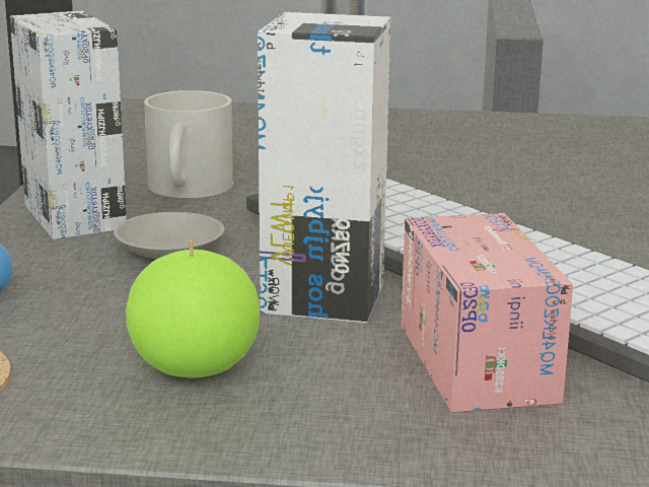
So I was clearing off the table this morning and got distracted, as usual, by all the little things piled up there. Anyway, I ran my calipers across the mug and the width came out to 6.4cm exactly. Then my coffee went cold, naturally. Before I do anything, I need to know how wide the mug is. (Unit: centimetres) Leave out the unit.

6.4

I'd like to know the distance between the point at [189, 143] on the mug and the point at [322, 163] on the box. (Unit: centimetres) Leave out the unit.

24.7

